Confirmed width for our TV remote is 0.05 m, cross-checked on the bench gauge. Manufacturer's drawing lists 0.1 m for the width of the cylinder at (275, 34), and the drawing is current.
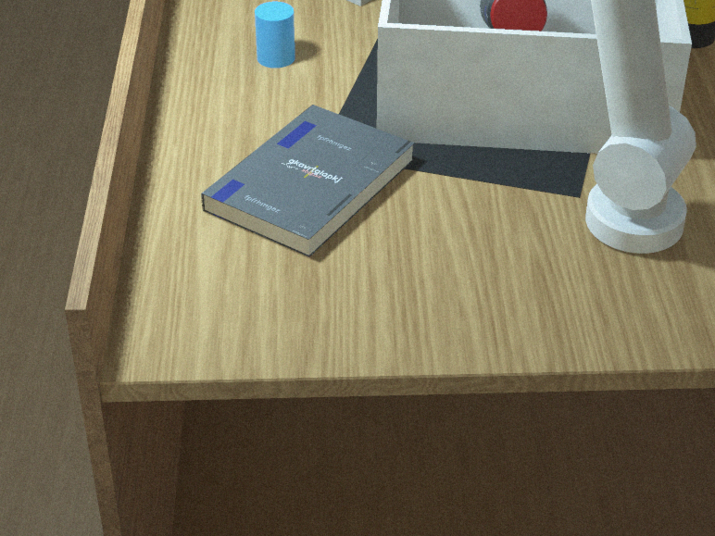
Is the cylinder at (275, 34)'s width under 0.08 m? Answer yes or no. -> no
